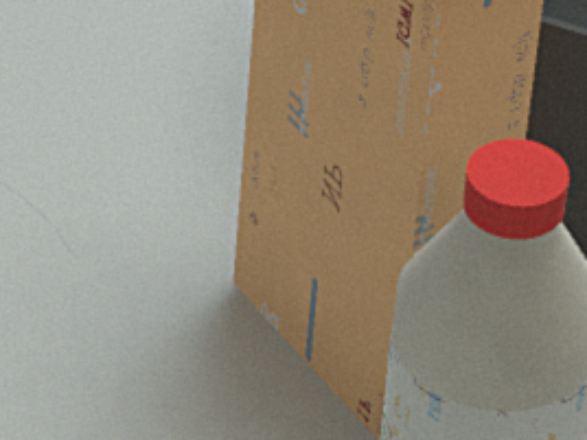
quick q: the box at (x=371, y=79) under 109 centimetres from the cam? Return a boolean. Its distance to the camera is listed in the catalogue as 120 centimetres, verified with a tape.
False
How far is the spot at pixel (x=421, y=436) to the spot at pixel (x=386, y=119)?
8 centimetres
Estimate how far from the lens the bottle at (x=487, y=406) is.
116 centimetres
